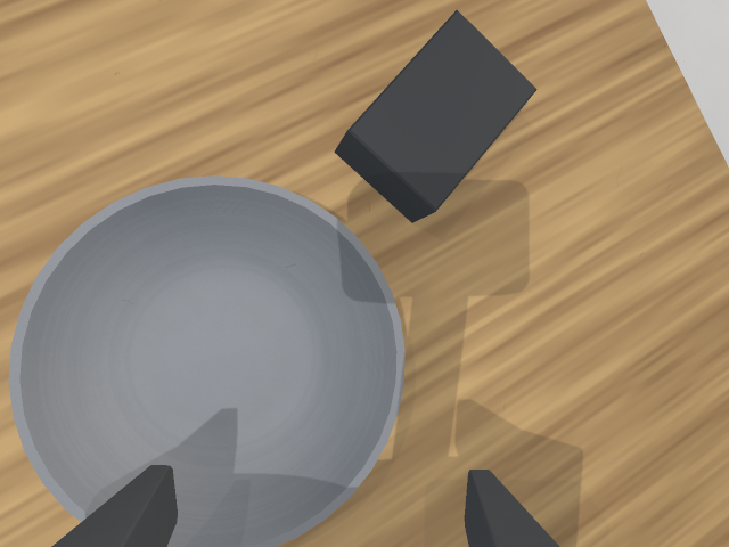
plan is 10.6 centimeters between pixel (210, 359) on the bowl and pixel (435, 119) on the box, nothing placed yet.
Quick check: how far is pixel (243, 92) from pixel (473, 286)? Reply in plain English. Just about 12.2 centimeters.
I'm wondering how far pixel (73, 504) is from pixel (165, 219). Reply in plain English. Around 9.3 centimeters, point to point.
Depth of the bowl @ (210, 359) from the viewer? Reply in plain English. It's roughly 20.5 centimeters from the lens.
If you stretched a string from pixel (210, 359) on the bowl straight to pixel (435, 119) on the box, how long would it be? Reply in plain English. Looks like 12.2 centimeters.
